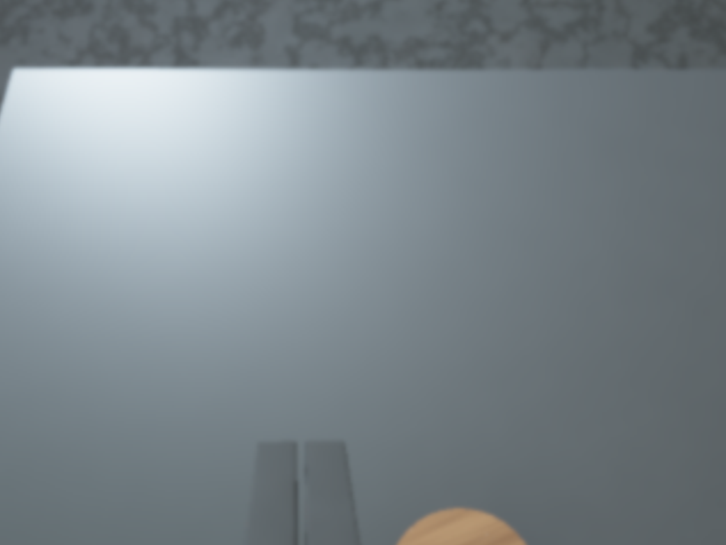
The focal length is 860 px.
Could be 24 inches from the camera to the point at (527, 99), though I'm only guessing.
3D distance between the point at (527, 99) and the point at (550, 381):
5.8 inches
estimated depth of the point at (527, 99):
17.4 inches
